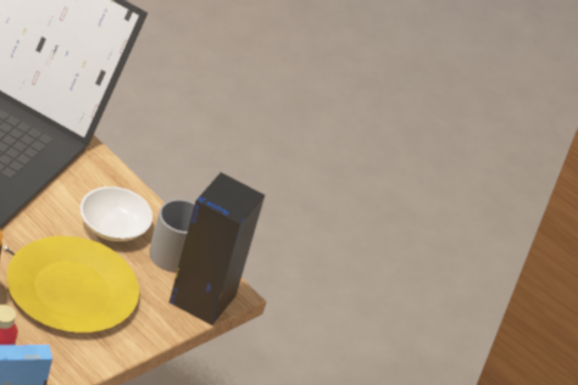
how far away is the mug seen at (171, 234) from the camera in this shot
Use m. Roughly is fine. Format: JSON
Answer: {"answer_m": 3.7}
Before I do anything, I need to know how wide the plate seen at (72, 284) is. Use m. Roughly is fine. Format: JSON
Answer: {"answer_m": 0.2}
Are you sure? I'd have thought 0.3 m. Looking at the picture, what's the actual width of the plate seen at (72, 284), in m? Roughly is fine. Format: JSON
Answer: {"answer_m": 0.2}
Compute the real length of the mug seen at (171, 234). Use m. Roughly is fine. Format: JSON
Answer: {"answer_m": 0.1}
